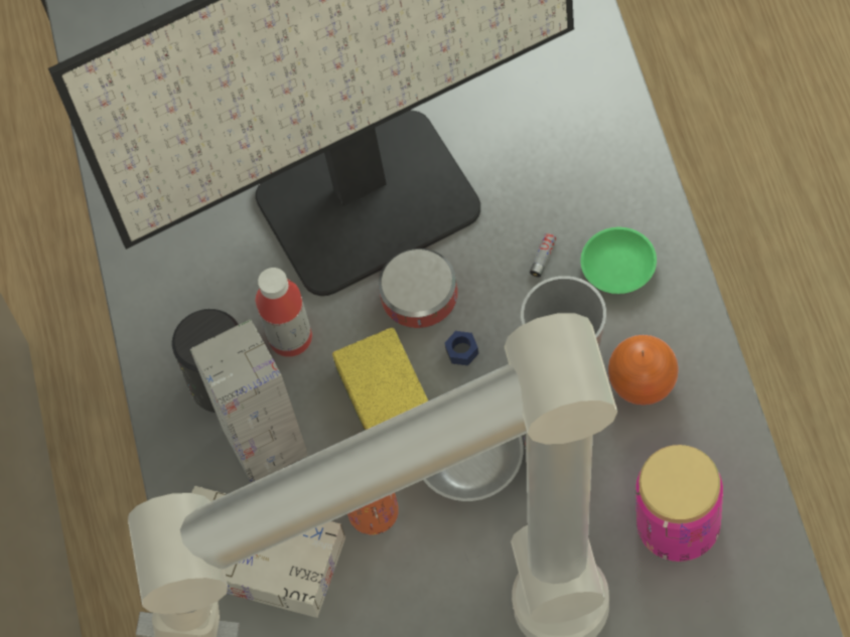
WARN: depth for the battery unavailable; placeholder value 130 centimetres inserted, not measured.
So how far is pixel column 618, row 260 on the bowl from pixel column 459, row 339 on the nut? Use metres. 0.2 m
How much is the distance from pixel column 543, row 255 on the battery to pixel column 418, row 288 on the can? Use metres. The distance is about 0.15 m.
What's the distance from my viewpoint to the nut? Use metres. The nut sits about 2.44 m away.
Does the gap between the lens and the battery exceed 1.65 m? Yep
